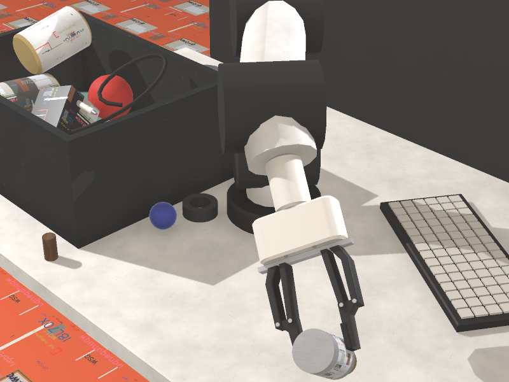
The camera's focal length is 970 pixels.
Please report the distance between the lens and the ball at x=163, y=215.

Close to 138.8 cm.

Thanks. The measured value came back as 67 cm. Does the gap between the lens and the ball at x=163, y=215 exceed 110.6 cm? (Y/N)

N

